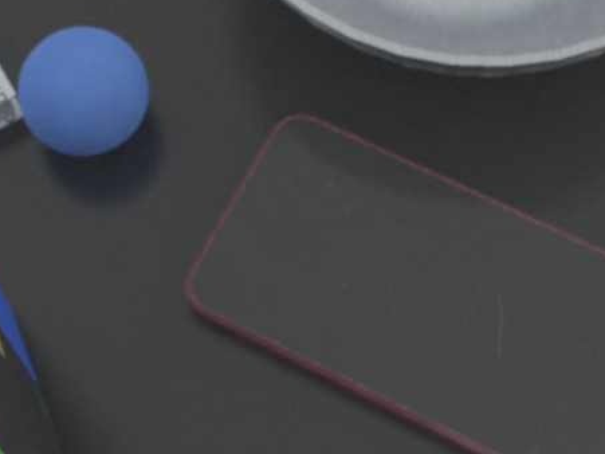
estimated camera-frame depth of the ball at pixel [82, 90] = 0.48 m
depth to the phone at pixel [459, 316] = 0.476 m
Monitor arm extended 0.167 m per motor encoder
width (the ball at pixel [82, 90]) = 0.039 m
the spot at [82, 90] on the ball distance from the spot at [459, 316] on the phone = 0.13 m
